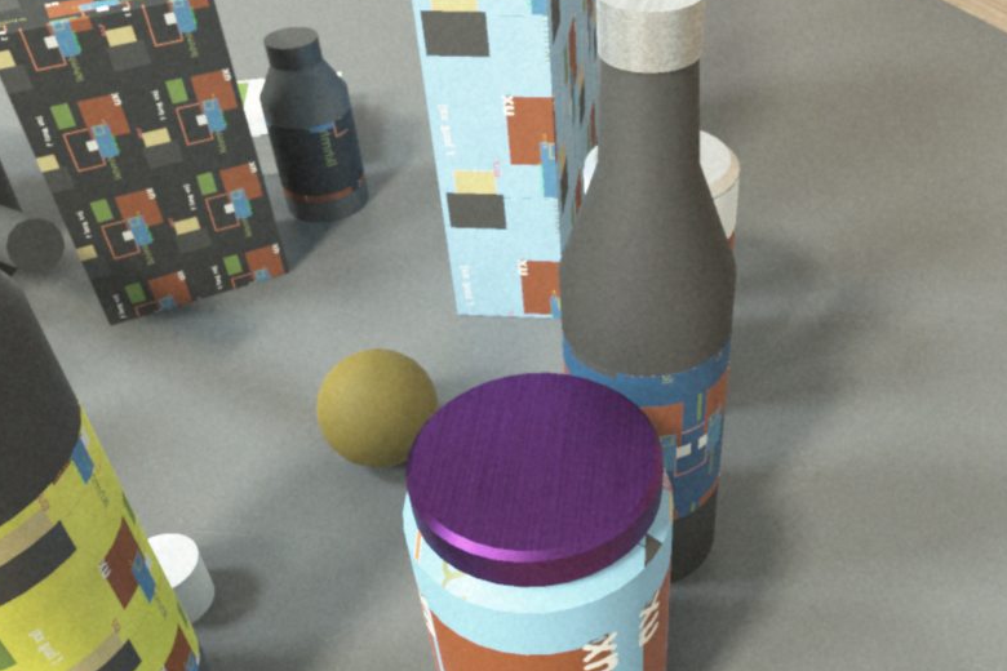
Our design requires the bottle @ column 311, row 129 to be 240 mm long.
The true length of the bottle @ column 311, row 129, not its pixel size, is 113 mm.
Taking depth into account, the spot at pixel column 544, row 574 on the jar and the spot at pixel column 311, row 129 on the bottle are 393 mm apart.
